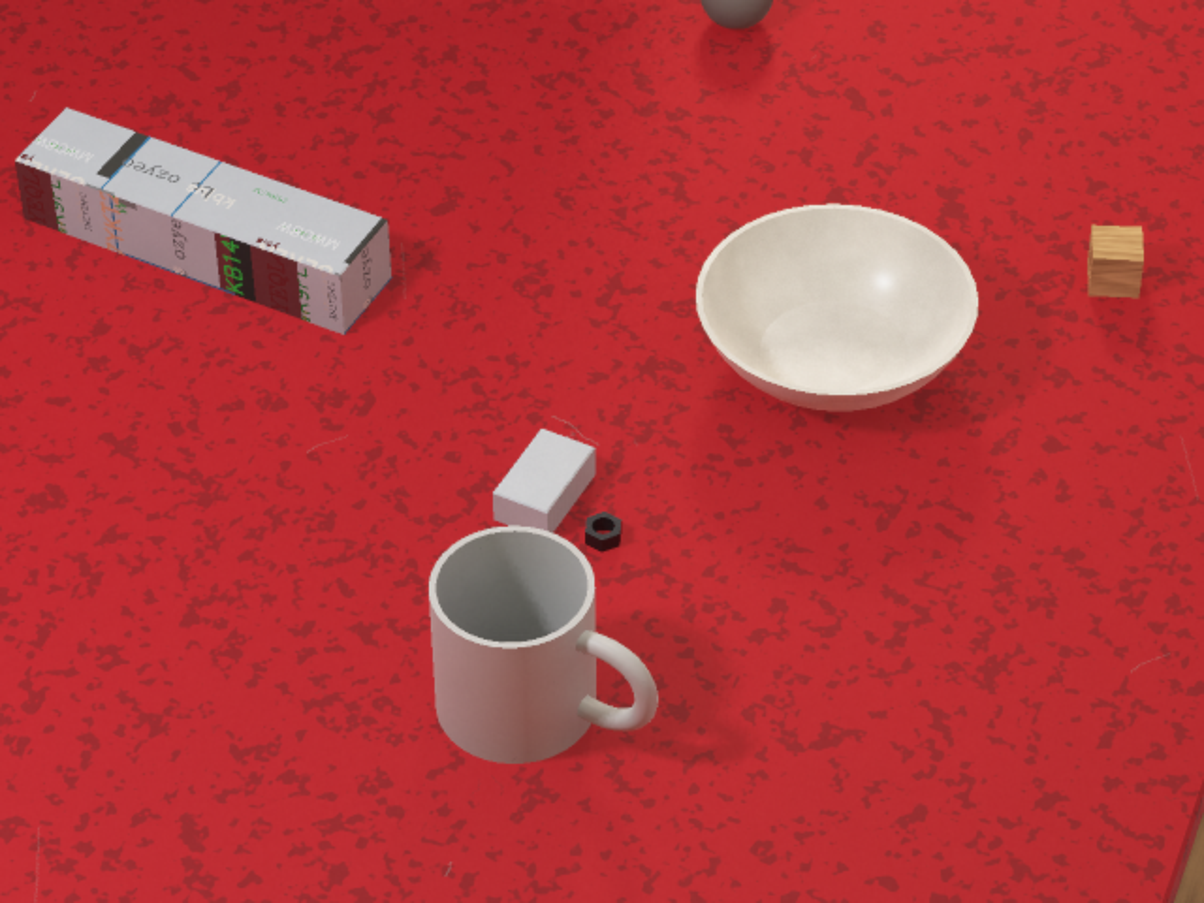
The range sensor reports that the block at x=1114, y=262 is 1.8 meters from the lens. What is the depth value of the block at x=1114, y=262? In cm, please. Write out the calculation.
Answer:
Depth = 180.0 cm (given)
So the depth is 180.0 cm.
